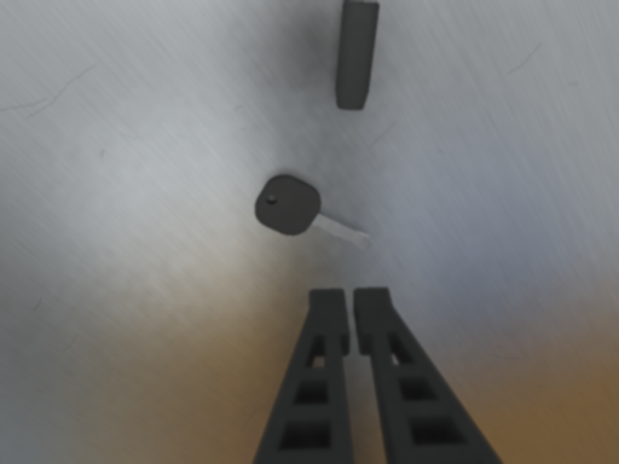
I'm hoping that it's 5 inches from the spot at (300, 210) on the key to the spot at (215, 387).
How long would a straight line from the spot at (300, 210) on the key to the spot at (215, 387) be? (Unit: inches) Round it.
4

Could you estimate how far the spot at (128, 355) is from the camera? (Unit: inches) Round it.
10

